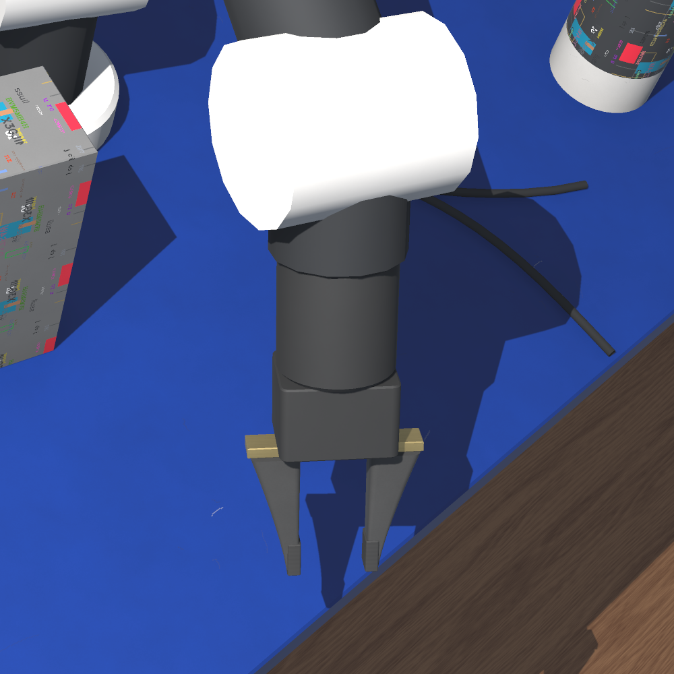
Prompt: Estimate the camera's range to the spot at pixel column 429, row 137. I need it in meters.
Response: 0.893

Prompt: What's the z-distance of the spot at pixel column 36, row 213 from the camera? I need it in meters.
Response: 1.069

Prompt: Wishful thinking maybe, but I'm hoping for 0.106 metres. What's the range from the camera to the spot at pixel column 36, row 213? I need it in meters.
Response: 1.069

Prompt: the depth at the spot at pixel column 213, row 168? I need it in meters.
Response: 1.335

